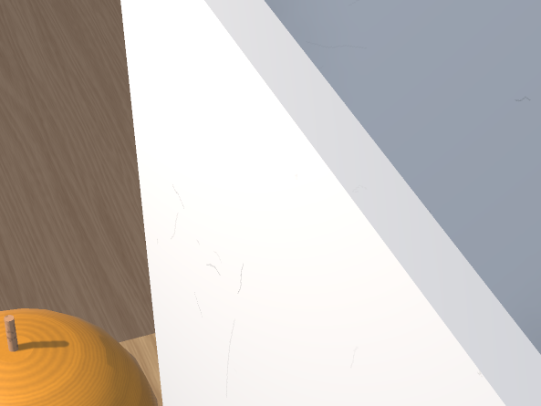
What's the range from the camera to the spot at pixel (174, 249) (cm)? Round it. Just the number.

52

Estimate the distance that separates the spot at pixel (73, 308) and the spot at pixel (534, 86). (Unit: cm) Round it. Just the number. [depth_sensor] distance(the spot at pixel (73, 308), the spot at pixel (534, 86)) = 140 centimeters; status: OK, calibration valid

140

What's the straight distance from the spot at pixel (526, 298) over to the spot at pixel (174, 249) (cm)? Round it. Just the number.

11

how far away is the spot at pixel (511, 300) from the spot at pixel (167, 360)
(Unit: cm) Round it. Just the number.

9

